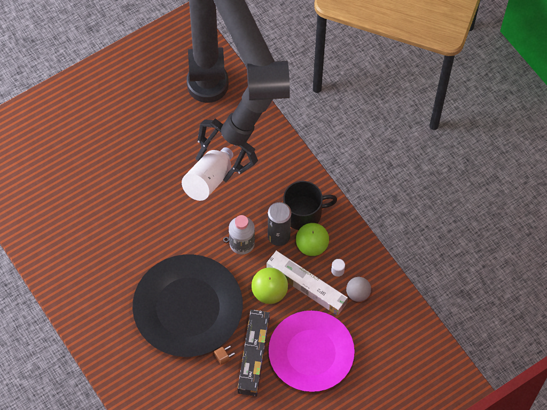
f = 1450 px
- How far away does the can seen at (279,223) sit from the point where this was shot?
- About 10.8 ft
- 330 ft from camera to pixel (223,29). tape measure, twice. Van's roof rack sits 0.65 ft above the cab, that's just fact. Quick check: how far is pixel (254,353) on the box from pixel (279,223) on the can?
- About 1 ft
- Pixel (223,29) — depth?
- That 330 ft doesn't fit this picture. I'd estimate 15.1 ft.
